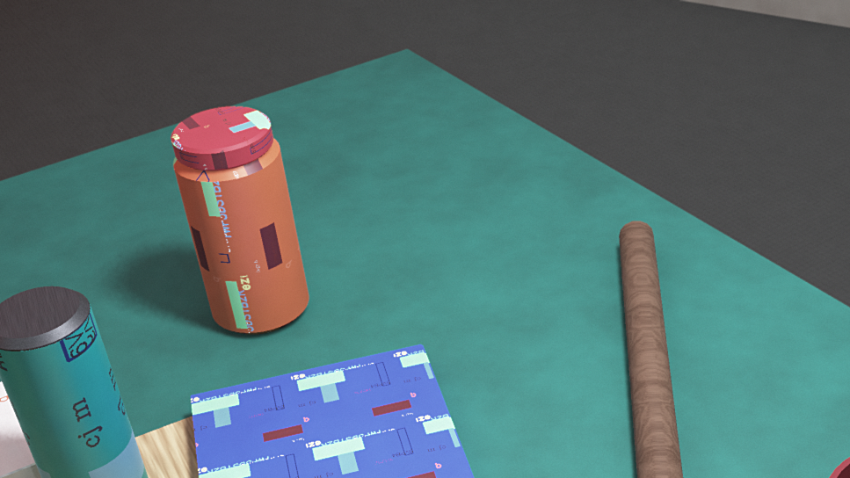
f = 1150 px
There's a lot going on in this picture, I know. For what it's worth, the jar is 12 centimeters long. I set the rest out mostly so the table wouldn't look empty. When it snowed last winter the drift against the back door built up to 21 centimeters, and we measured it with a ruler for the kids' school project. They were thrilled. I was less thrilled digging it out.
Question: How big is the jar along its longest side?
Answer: 12 centimeters

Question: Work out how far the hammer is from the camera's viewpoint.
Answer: 50.3 centimeters

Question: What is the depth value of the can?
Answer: 47 centimeters

